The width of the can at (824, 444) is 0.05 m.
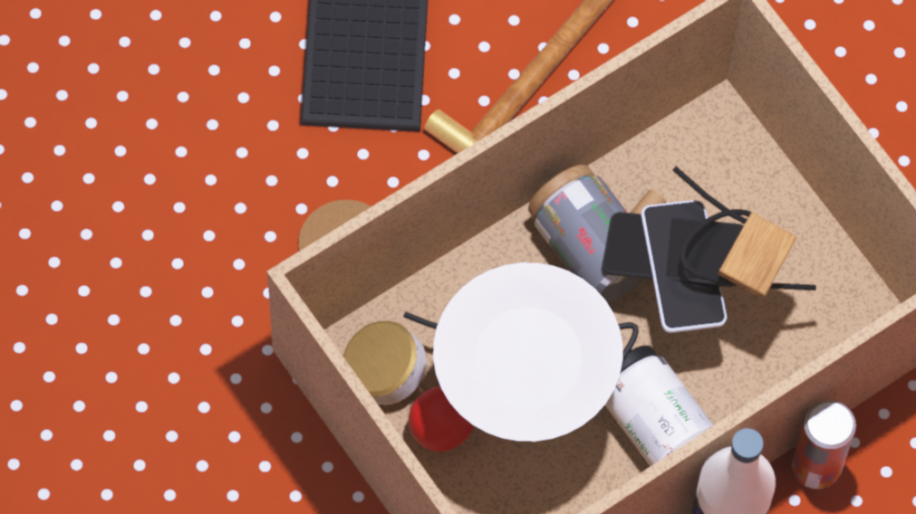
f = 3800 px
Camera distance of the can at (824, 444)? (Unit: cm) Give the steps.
Physical span = 5.0 cm, as given
Edge pixels: (799, 436), (847, 452)
Span in pixels = sqrt((847 - 799)^2 + (452 - 436)^2) = 51 px
Distance from the camera = focal length * physical span / span in pixels = 3800 * 5.0 / 51 = 372.5 cm
